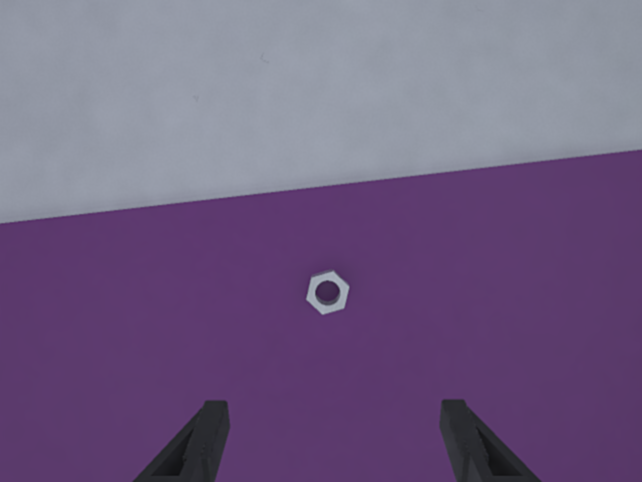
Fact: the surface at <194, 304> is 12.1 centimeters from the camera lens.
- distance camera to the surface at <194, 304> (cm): 12.1
